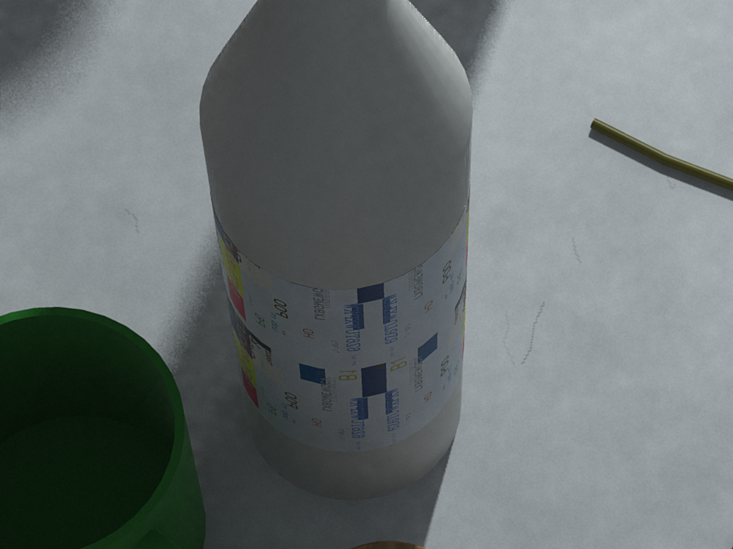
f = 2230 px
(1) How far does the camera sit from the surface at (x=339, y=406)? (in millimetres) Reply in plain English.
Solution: The scene depth at the surface at (x=339, y=406) is 698 mm.
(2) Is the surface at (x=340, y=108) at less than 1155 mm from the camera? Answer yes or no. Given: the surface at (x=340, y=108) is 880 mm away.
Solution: Yes.
